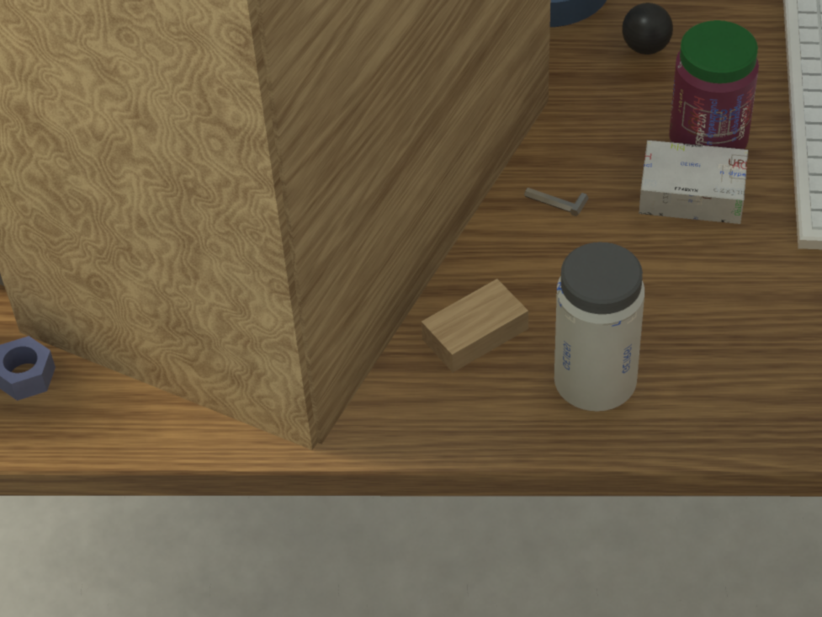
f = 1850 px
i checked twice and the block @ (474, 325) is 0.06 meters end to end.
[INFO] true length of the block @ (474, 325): 0.06 meters
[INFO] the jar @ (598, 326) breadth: 0.05 meters
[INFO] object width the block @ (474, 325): 0.04 meters
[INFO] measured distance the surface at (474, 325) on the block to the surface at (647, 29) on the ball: 0.27 meters
